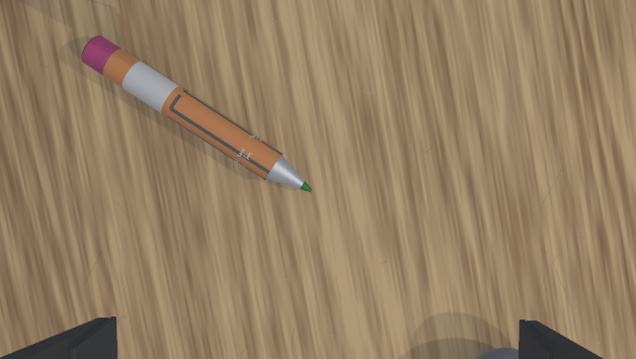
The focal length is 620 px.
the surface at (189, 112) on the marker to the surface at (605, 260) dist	228 mm
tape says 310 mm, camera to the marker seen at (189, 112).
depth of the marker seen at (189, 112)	310 mm
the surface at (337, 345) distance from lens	331 mm
